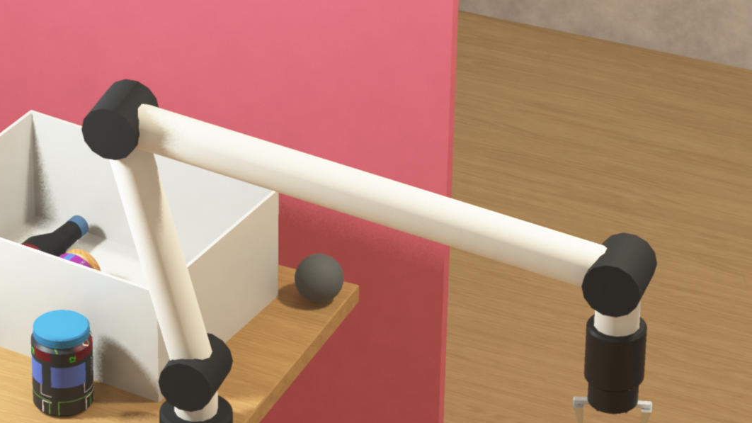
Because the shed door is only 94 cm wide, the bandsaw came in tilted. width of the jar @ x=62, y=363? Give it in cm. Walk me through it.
Distance from the camera ≈ 487.6 cm
Endpoints: (32, 363), (92, 362)
Apparent size = √((92 − 32)² + (363 − 362)²) = 60 px
Focal length ≈ 3790 px
Physical size = distance from the camera × apparent size ÷ focal length = 487.6 × 60 ÷ 3790 = 7.7 cm
